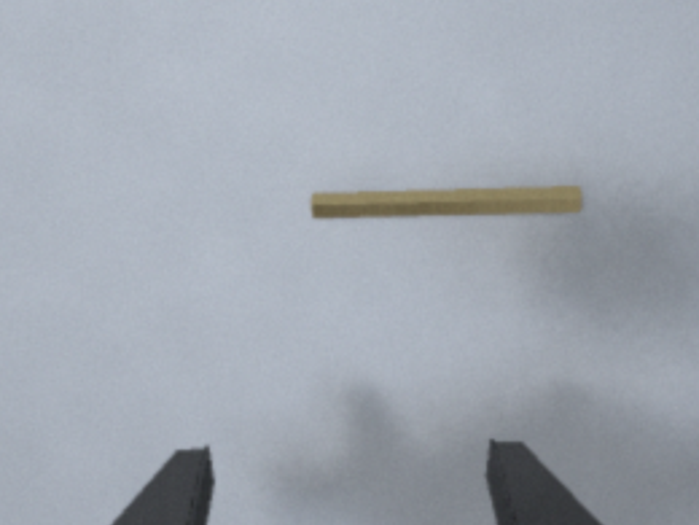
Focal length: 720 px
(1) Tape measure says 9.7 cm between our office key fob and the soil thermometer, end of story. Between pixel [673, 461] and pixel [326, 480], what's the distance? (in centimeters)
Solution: 10.3
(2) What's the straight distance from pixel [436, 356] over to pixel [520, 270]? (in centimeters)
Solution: 3.5
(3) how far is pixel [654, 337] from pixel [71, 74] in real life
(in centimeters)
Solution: 15.8
